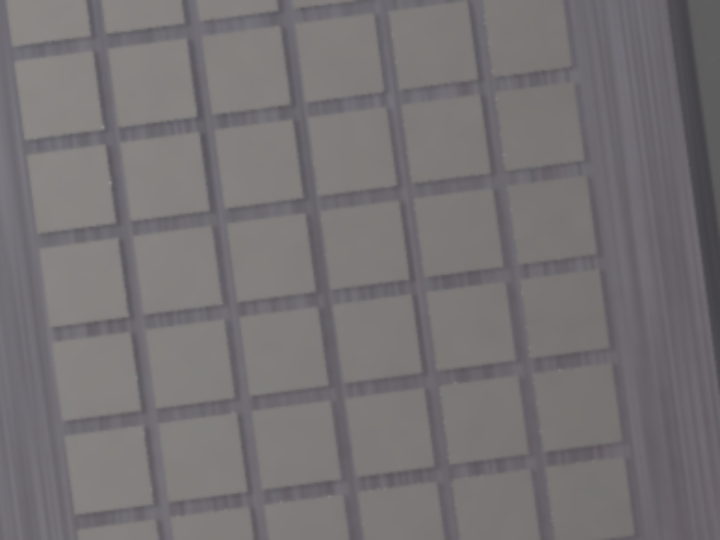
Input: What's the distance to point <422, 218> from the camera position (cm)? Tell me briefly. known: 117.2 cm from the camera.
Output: The distance between the lens and point <422, 218> is 117.2 cm.
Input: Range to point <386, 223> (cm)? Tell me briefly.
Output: The camera is separated from point <386, 223> by 117.2 cm.
